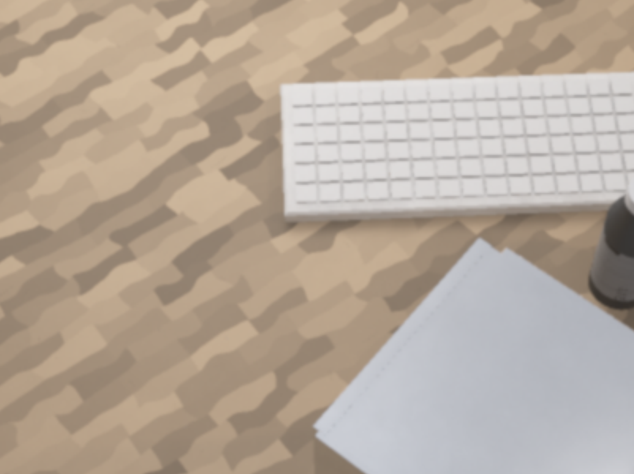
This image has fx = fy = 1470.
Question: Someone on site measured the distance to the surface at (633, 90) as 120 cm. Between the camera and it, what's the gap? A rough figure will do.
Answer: 120 cm.

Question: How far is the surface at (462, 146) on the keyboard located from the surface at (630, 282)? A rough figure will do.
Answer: 18 cm.

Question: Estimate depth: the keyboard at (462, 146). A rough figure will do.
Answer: 117 cm.

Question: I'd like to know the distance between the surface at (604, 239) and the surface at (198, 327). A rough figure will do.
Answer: 31 cm.

